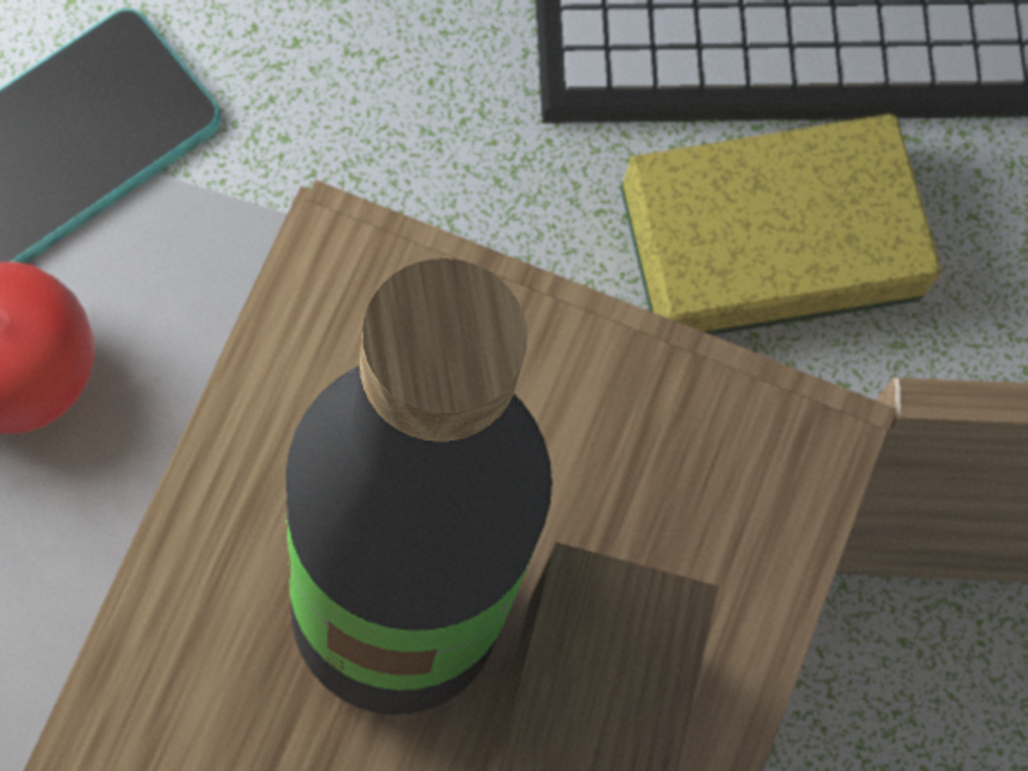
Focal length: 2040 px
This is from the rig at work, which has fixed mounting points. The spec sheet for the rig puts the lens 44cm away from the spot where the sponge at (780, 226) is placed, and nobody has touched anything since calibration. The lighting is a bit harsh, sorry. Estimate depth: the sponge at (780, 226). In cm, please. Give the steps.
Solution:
Distance from the camera = 44.0 cm (your figure)
Answer: 44.0 cm
